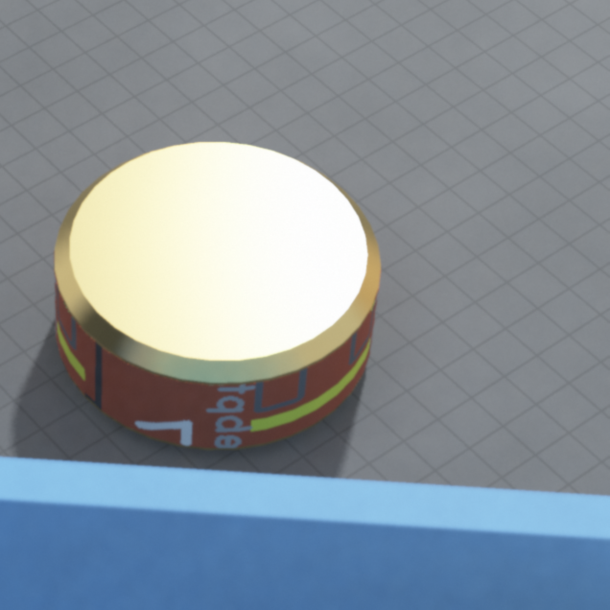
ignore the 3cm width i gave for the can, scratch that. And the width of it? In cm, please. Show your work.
Depth ≈ 61.8 cm
Endpoints: (55, 296), (377, 296)
Size in the image = 377 - 55 = 322 px
Focal length ≈ 2410 px
Actual size = depth · size in the image / focal length = 61.8 · 322 / 2410 = 8.3 cm
